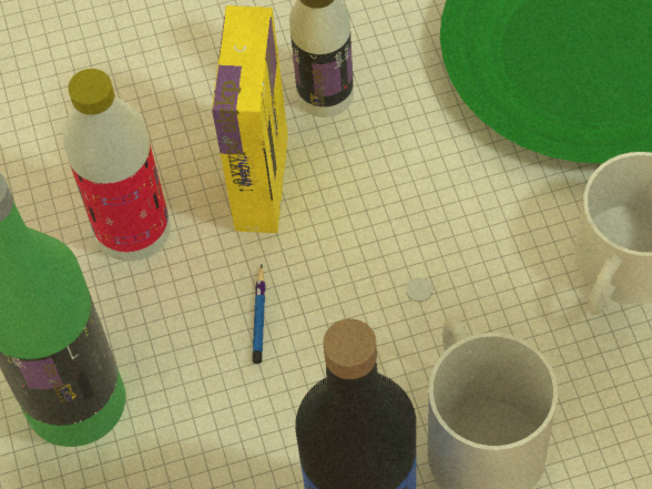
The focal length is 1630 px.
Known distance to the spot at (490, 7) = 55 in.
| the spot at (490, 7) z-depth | 55 in |
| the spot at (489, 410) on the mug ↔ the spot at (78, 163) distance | 13.9 in |
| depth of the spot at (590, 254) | 48.6 in |
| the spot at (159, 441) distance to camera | 48.1 in |
